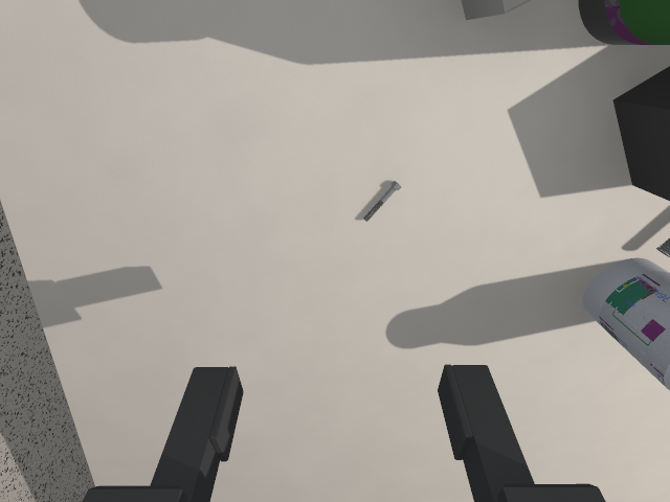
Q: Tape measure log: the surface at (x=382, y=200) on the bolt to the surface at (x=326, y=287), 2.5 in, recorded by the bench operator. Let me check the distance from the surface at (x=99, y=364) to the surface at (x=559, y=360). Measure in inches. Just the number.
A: 12.5
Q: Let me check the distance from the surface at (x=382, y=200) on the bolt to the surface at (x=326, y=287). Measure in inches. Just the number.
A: 2.5
